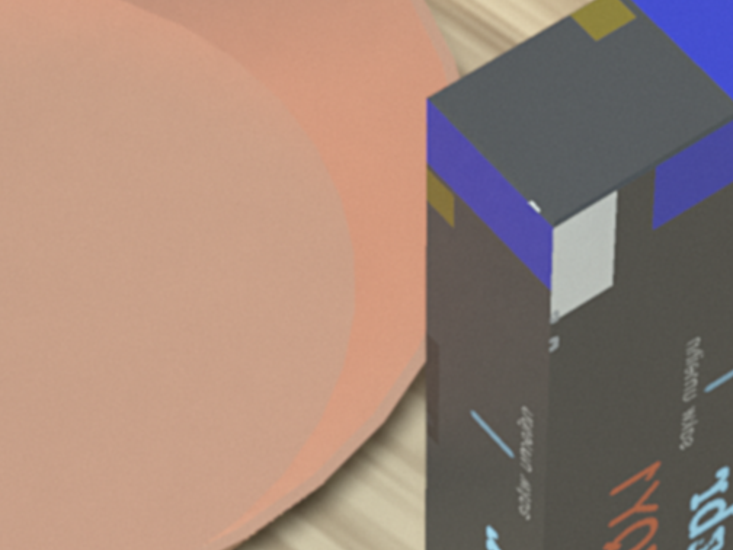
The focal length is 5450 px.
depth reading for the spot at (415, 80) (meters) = 1.233
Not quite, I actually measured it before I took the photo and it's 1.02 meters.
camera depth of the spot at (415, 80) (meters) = 1.02
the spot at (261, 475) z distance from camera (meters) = 0.999
